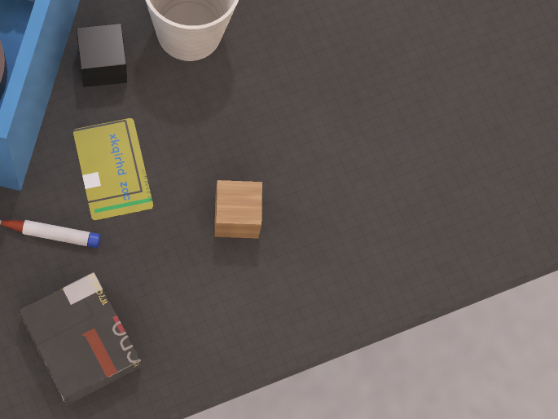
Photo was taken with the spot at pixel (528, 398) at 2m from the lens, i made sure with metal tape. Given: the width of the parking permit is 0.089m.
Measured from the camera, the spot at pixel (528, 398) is 2m away.
